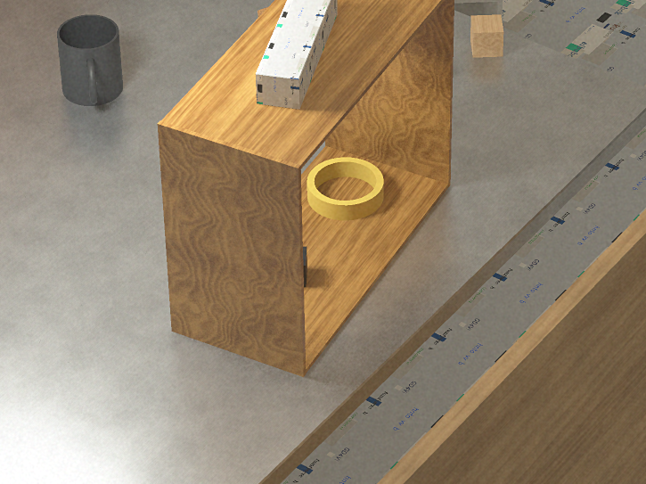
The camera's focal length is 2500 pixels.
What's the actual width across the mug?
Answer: 0.08 m
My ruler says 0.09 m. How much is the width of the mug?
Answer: 0.09 m
